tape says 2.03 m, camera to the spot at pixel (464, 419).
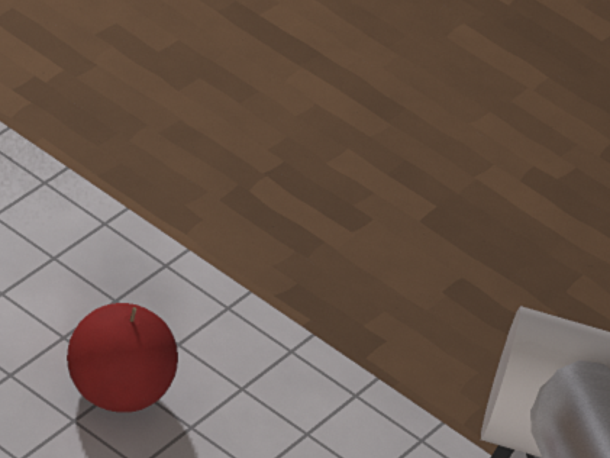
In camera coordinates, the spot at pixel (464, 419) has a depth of 2.03 m.
